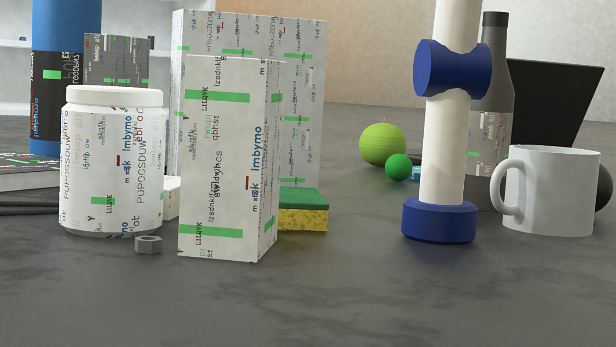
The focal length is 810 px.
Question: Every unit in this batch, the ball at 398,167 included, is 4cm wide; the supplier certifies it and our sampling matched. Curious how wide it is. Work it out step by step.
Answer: Actual size = 4.0 cm (given)
There's nothing to calculate: the width is 4.0 cm.
